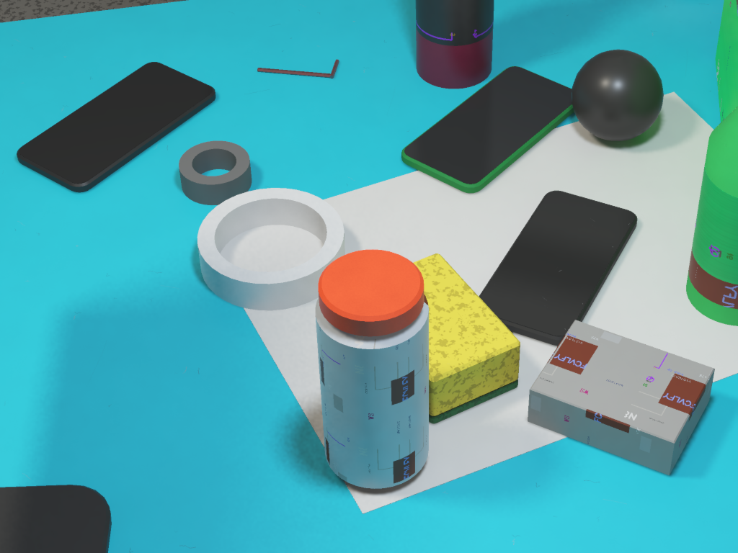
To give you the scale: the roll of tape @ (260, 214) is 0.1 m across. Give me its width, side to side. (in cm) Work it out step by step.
Real size ≈ 10.0 cm (from the question)
Answer: 10.0 cm
